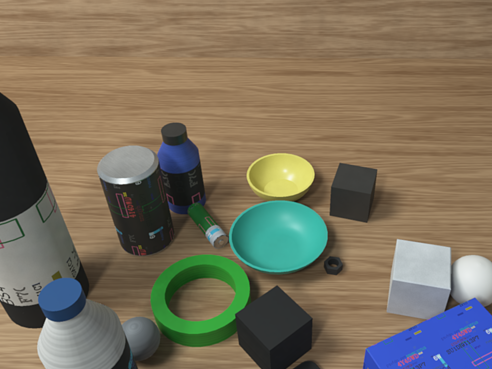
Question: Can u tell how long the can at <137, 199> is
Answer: Looks like 5.2 inches.

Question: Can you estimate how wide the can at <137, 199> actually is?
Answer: It's about 2.5 inches across.

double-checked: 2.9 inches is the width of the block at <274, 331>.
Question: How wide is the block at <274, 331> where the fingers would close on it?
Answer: 2.9 inches

